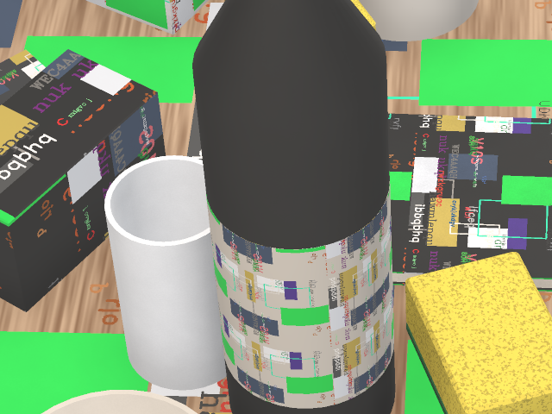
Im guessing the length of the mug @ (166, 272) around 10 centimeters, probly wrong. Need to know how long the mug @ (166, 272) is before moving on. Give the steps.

Depth: about 113.1 cm
Edges: (150, 159), (176, 389)
Span in pixels = sqrt((176 - 150)^2 + (389 - 159)^2) = 231 px
Focal length: about 2170 px
Physical span = depth * span in pixels / focal length = 113.1 * 231 / 2170 = 12.0 cm
